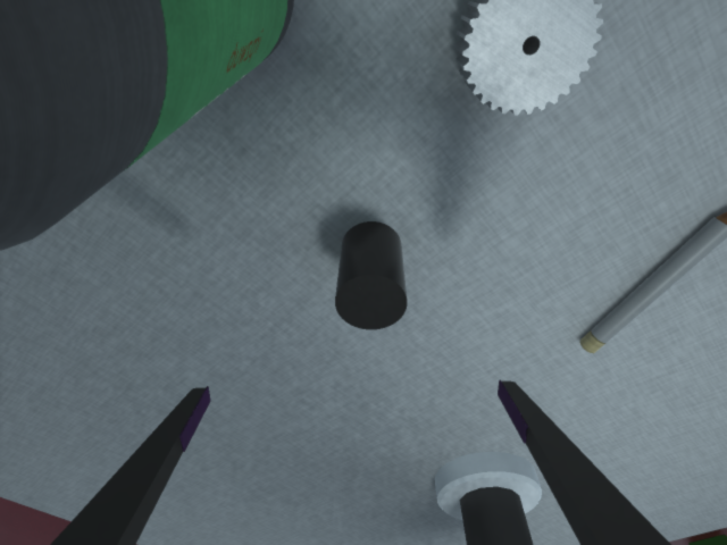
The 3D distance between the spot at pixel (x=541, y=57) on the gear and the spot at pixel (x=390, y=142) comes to 7 centimeters.
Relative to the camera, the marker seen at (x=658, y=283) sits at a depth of 22 centimeters.
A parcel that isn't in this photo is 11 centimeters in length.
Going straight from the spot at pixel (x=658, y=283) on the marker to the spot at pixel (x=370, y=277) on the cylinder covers 16 centimeters.
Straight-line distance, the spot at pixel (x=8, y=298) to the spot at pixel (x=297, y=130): 22 centimeters.
